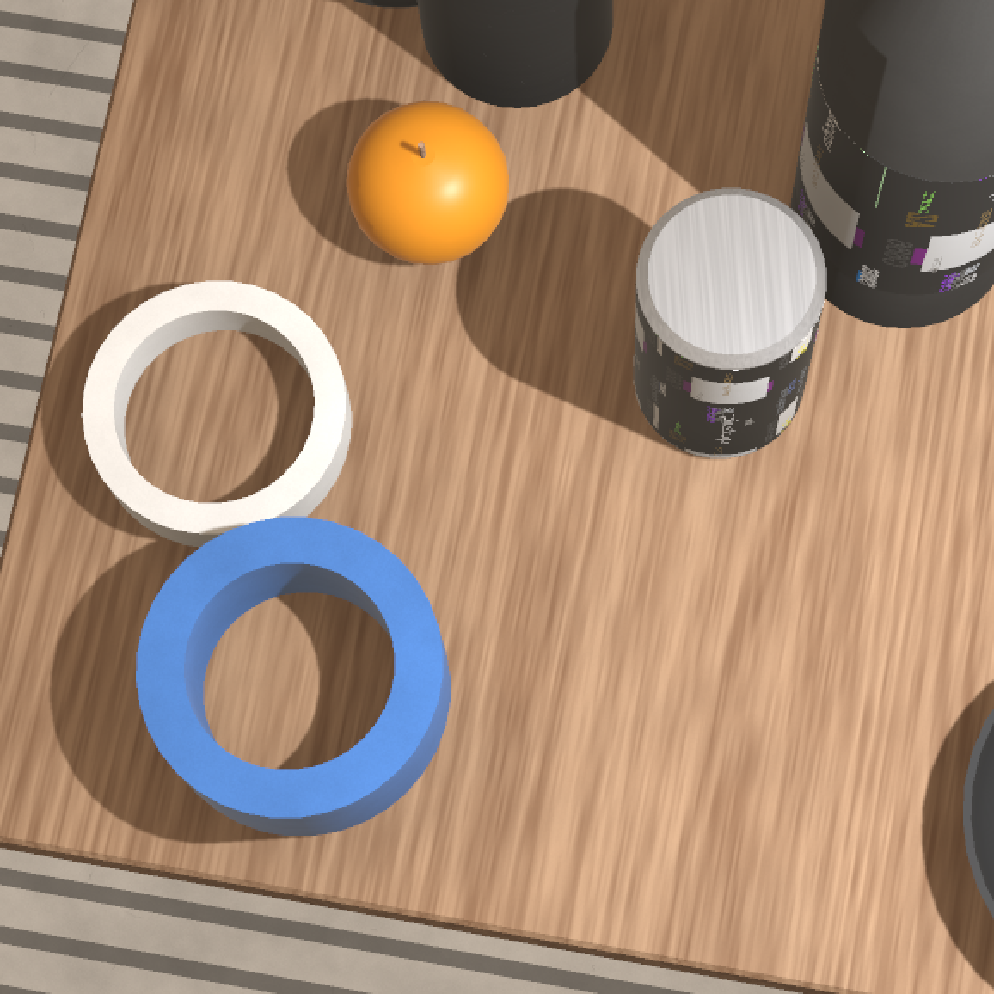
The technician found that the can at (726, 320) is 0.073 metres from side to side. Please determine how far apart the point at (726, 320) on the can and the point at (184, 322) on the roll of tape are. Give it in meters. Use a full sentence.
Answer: The direct distance between the point at (726, 320) on the can and the point at (184, 322) on the roll of tape works out to 0.27 metres.
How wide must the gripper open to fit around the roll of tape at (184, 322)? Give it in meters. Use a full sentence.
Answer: The roll of tape at (184, 322) measures 0.115 metres across.
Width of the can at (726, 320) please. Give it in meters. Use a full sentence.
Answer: The span of the can at (726, 320) from edge to edge is 0.073 metres.
